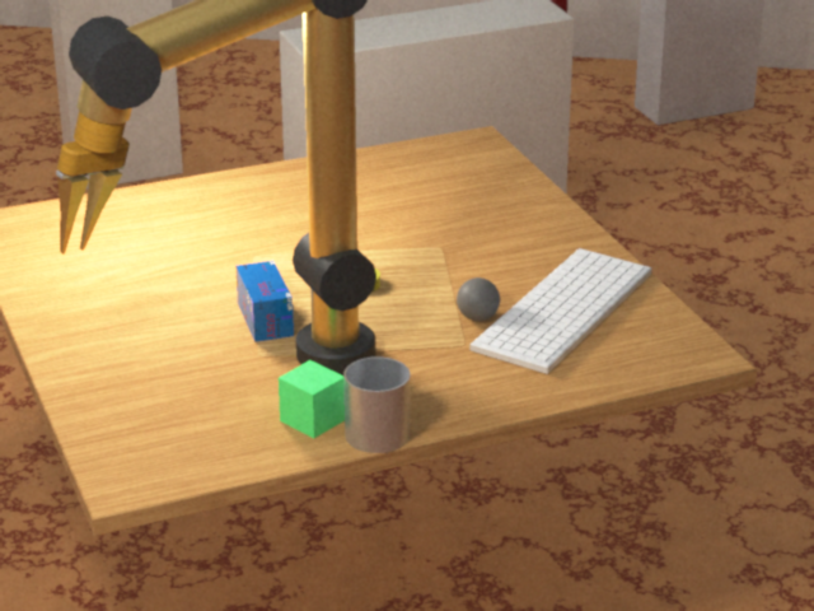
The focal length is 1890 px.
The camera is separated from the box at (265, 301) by 2.8 m.
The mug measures 0.09 m across.
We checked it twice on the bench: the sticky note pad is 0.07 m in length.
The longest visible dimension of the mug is 0.13 m.
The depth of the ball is 2.85 m.
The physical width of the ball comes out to 0.06 m.
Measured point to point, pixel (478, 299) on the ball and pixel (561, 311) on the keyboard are 0.13 m apart.
